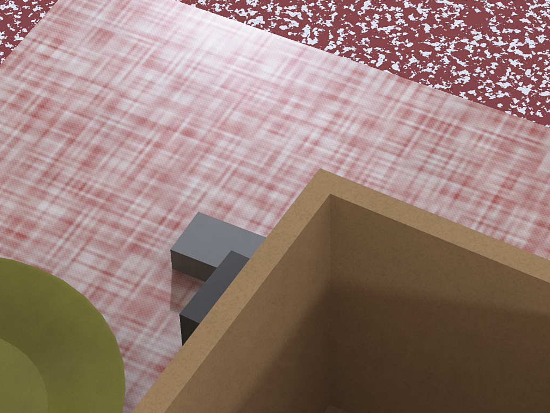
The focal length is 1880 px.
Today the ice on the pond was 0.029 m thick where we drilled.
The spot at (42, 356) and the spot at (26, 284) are 0.046 m apart.
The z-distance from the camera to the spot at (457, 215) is 1.116 m.
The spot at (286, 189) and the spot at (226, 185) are 0.037 m apart.
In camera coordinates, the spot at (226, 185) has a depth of 1.136 m.
